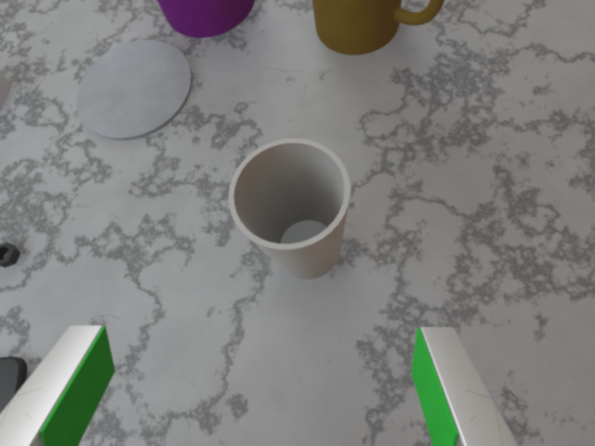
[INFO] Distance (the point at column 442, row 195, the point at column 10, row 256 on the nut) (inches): 12.9
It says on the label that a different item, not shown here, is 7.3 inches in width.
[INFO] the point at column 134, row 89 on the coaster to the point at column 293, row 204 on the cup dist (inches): 7.7
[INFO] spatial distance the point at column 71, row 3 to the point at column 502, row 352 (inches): 19.5
